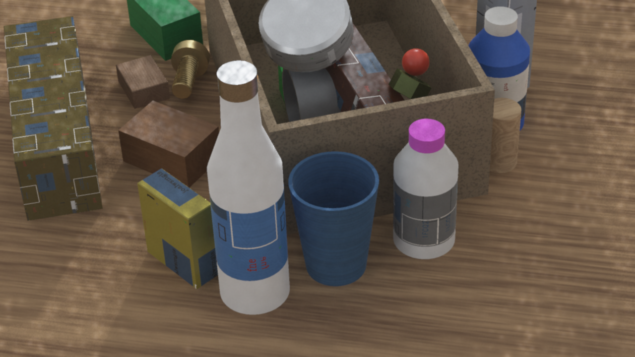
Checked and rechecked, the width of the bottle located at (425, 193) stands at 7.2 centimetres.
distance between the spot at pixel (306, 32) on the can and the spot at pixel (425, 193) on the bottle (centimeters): 27.3
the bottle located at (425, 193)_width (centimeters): 7.2
